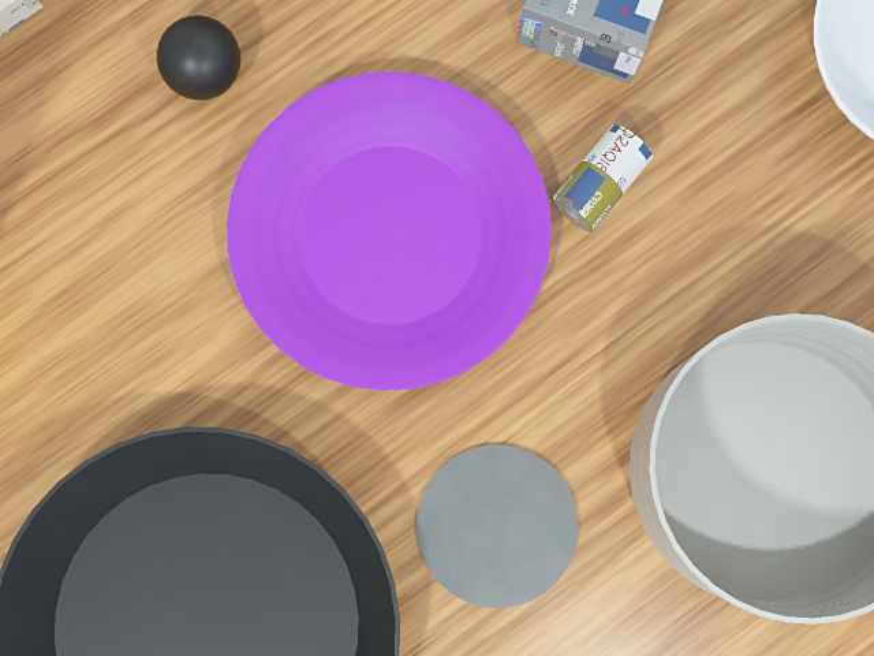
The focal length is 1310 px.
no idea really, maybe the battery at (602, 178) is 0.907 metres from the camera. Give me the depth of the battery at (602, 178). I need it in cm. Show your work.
Real size ≈ 6.5 cm
Edges: (568, 219), (635, 137)
Apparent size = √((635 - 568)² + (219 - 137)²) = 106 px
Depth = focal length · real size / apparent size = 1310 · 6.5 / 106 = 80.3 cm
